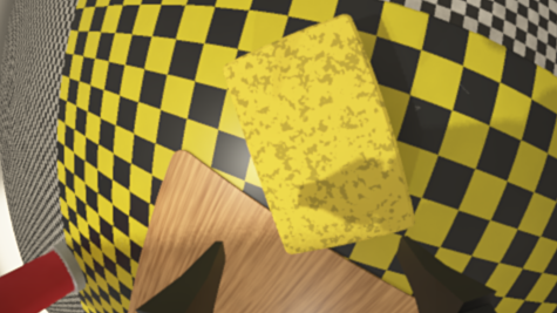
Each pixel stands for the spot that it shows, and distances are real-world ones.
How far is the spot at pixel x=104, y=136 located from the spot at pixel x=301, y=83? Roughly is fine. 22 cm
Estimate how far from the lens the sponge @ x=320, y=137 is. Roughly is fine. 12 cm
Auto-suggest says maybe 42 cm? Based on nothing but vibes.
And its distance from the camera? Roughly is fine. 12 cm
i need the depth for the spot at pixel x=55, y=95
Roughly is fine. 147 cm
